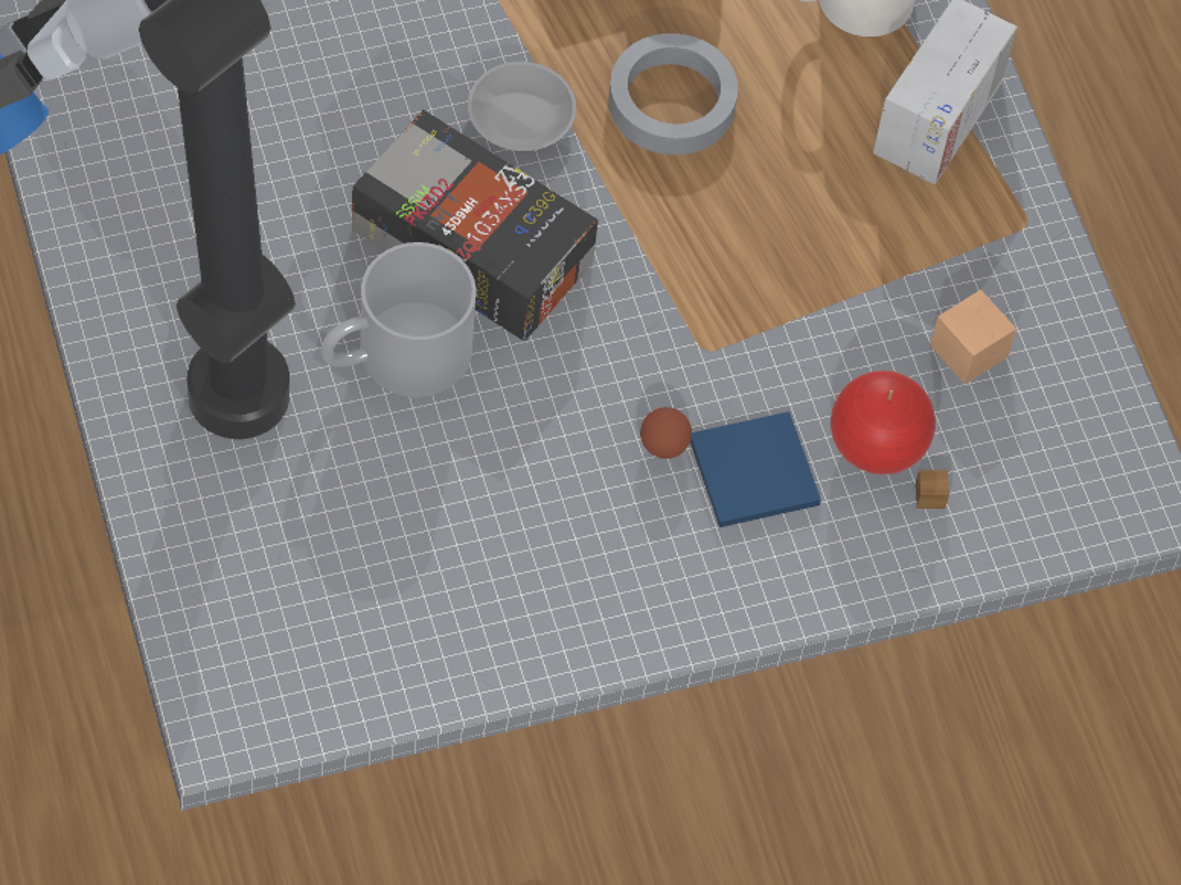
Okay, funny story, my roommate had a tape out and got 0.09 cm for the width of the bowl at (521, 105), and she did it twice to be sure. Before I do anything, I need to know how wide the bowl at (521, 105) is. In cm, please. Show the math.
0.09 cm can't be right, so I'll go by the picture.
Depth ≈ 305.9 cm
Edges: (468, 105), (575, 105)
Size in pixels = 575 - 468 = 107 px
Focal length ≈ 3760 px
Real size = depth × size in pixels / focal length = 305.9 × 107 / 3760 = 8.7 cm
